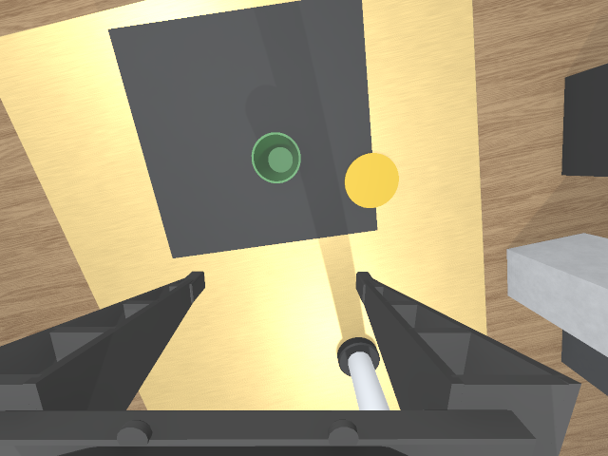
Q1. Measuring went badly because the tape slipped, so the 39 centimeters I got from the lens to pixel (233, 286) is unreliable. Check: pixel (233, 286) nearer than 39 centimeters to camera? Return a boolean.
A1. false

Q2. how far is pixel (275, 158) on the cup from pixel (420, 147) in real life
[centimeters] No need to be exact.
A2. 26

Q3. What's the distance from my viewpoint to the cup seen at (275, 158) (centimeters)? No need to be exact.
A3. 44

